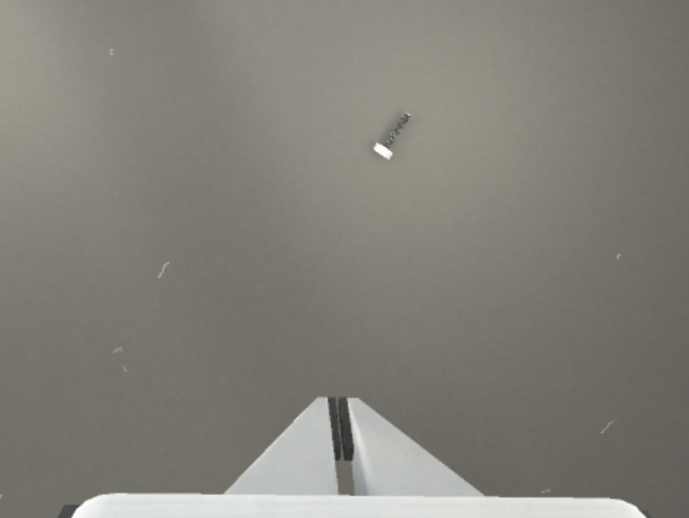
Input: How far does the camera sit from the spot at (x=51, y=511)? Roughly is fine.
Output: ~0.4 metres
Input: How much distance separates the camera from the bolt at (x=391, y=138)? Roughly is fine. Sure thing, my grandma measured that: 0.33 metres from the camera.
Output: 0.33 metres
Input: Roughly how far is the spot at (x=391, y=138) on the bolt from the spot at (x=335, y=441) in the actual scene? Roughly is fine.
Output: ~0.24 metres
